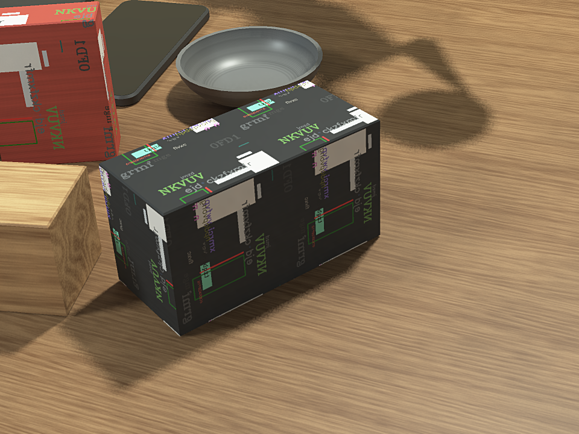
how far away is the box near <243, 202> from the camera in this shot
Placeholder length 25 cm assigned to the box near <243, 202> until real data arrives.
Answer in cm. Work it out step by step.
True size ≈ 14.5 cm
Edges: (115, 259), (379, 153)
Size in the image = sqrt((379 - 115)^2 + (259 - 153)^2) = 284 px
Focal length ≈ 1080 px
Distance = focal length * true size / size in the image = 1080 * 14.5 / 284 = 55.1 cm
